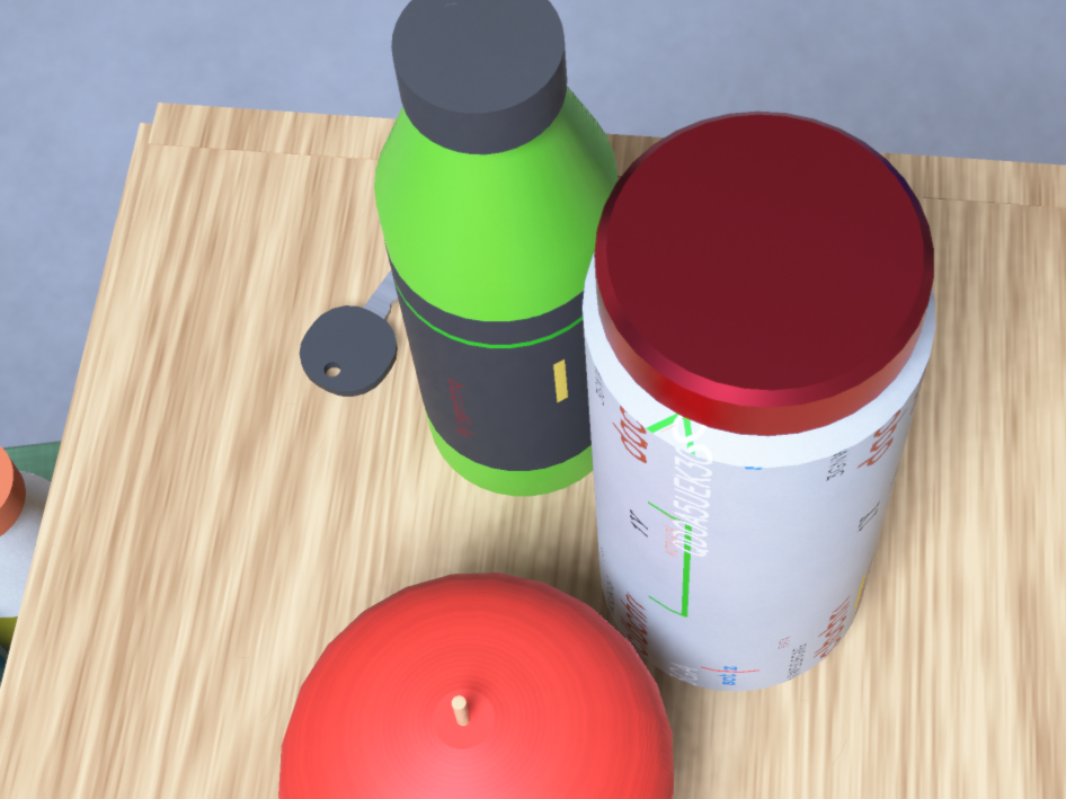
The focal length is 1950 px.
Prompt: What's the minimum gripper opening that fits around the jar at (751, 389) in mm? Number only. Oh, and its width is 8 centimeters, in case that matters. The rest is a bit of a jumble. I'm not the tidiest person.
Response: 80

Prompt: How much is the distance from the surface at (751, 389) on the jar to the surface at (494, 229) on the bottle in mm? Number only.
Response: 103

